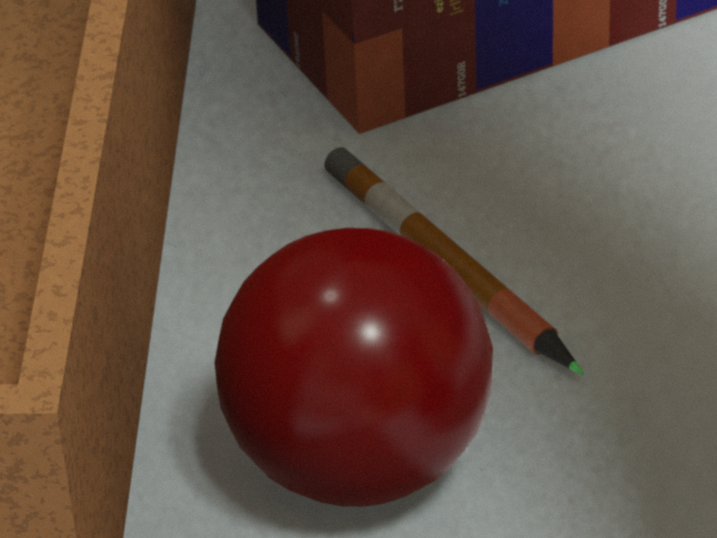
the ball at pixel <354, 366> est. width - 5.5 cm
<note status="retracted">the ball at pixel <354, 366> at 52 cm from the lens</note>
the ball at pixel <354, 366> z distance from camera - 52.5 cm
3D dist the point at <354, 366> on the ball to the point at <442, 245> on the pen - 9.7 cm
